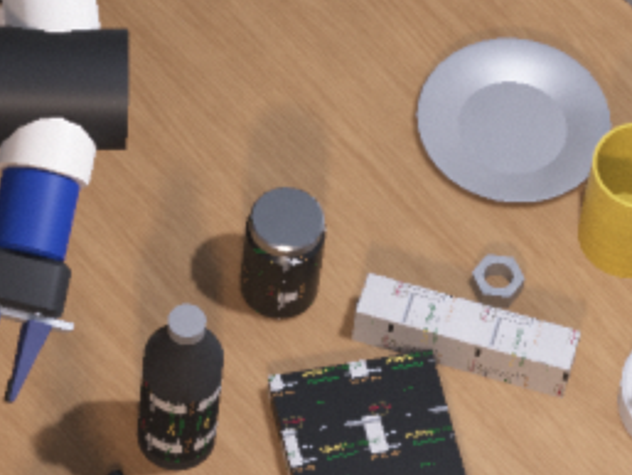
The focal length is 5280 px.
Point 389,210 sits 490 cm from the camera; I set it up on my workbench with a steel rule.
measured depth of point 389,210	490 cm
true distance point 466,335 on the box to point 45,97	54 cm
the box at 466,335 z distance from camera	477 cm
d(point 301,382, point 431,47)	40 cm
